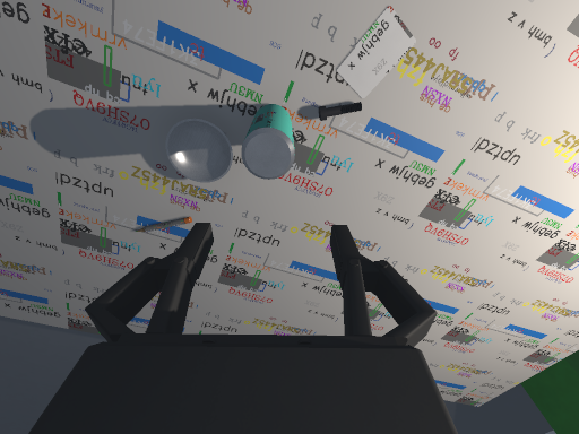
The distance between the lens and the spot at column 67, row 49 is 31.4 cm.
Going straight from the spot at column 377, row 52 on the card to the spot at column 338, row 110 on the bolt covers 7.9 cm.
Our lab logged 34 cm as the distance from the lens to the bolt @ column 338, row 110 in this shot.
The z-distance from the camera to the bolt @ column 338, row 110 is 34 cm.
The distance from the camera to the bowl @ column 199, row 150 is 37.7 cm.
